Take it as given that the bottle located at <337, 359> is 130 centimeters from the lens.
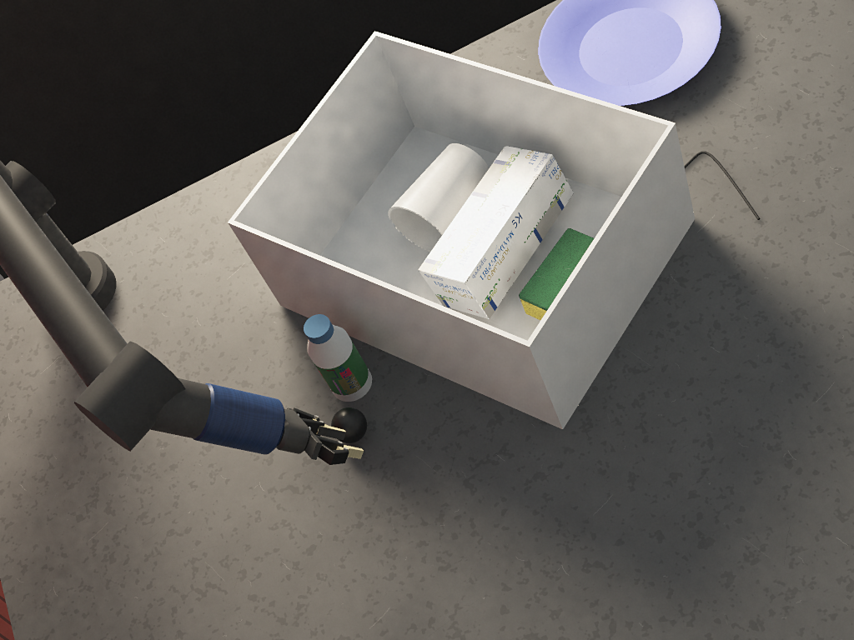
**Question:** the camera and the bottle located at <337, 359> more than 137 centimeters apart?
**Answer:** No

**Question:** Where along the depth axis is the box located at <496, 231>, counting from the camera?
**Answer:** Approx. 133 centimeters

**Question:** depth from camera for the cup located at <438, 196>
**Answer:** Approx. 138 centimeters

